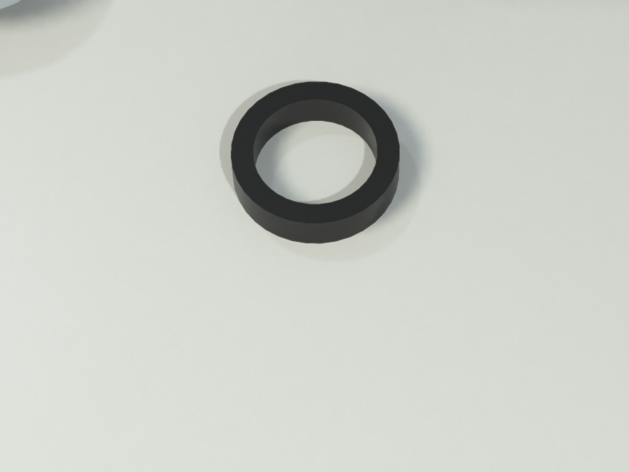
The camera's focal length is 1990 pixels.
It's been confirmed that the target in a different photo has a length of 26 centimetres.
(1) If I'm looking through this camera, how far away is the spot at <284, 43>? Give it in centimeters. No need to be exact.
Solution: 129 centimetres
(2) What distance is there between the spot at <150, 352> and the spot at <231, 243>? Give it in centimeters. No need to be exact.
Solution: 9 centimetres
